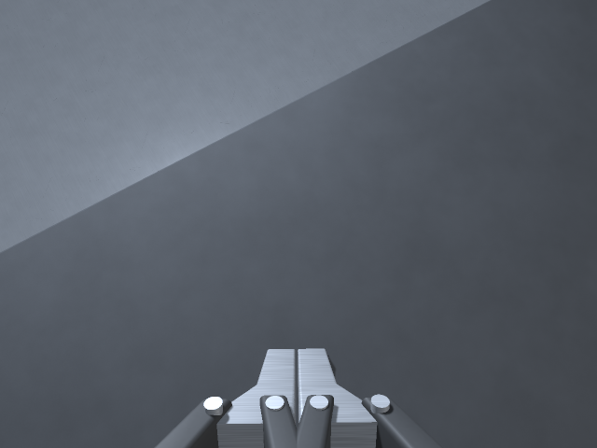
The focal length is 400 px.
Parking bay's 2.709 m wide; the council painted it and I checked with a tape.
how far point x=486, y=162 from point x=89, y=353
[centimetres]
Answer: about 40.4 centimeters
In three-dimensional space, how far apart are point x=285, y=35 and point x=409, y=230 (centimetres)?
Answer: about 118.7 centimeters
